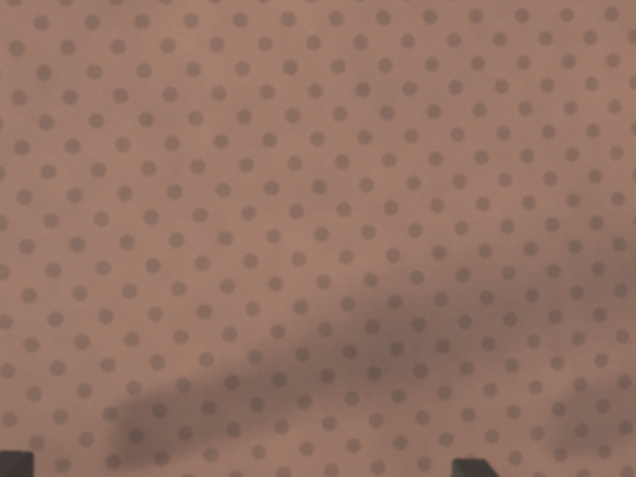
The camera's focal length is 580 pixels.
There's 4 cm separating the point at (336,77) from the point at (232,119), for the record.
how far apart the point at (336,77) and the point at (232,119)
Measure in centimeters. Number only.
4
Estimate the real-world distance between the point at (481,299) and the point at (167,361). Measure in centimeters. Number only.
11.5
